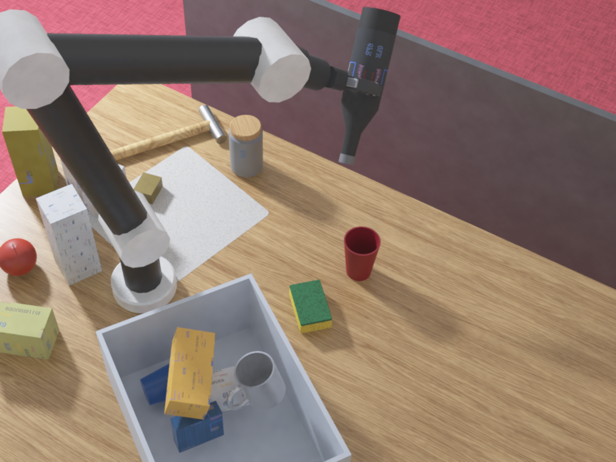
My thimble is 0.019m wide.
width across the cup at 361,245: 0.06m.
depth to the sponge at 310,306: 1.86m.
